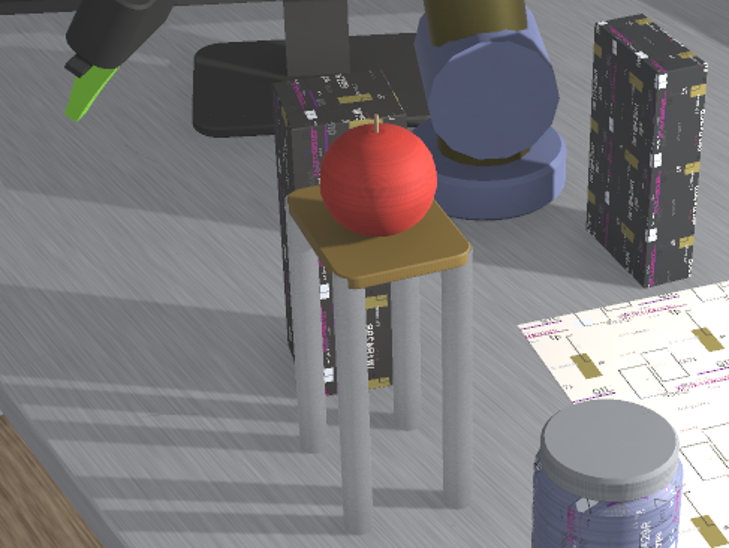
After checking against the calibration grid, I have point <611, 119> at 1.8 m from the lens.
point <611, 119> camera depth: 1.8 m
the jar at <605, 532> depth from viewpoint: 1.266 m
